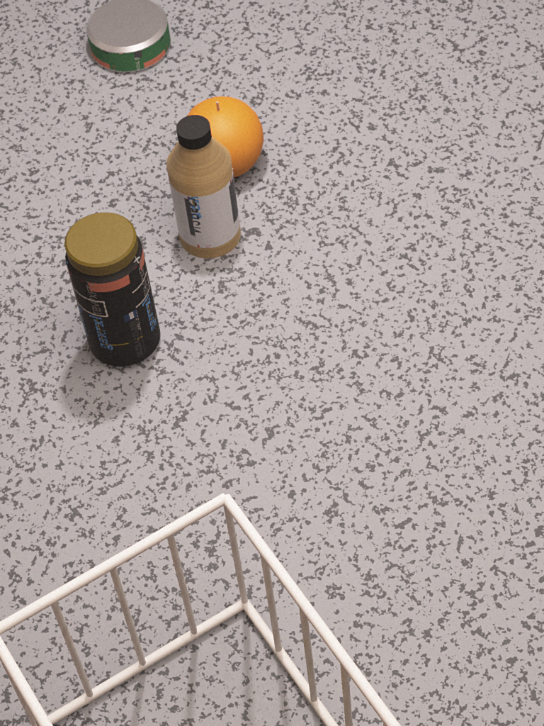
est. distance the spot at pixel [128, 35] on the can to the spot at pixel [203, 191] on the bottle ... 29.6cm
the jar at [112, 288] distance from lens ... 130.7cm
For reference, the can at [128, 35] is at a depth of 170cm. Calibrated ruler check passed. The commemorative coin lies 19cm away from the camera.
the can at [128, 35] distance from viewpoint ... 170cm
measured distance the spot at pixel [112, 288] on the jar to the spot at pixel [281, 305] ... 19.8cm
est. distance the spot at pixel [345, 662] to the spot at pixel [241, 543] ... 28.3cm
